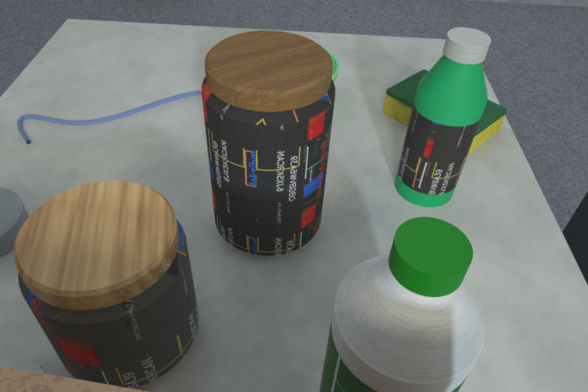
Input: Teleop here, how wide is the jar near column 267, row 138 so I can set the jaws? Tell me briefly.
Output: Measured across, the jar near column 267, row 138 comes to 8 cm.
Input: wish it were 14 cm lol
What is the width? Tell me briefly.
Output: Measured across, the jar near column 267, row 138 comes to 8 cm.
